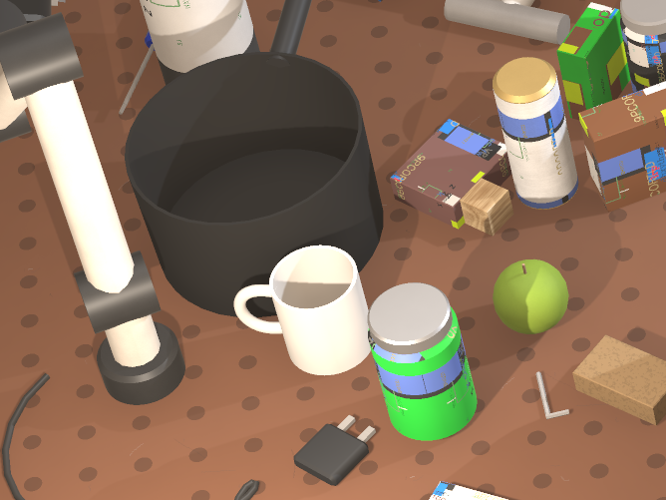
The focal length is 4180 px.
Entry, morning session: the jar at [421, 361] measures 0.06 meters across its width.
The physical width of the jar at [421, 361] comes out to 0.06 meters.
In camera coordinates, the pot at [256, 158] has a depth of 3.08 meters.
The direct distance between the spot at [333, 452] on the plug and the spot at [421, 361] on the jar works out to 0.1 meters.
